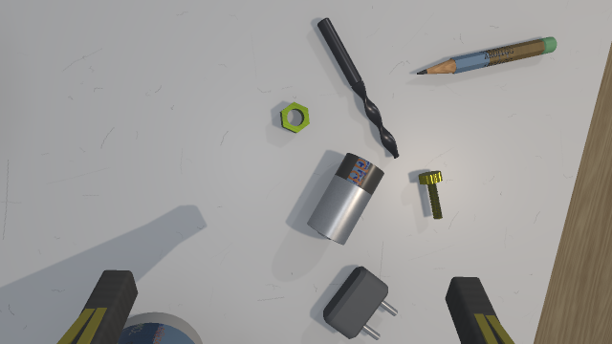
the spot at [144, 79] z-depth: 23.2 cm
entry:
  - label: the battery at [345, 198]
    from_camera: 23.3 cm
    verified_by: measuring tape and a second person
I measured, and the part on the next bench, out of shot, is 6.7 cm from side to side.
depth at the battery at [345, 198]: 23.3 cm
